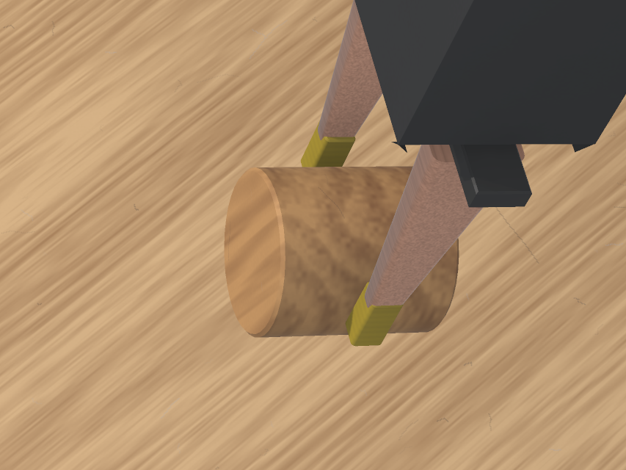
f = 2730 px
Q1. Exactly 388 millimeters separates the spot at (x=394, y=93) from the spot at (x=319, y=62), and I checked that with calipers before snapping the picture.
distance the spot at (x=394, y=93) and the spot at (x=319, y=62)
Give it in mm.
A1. 388

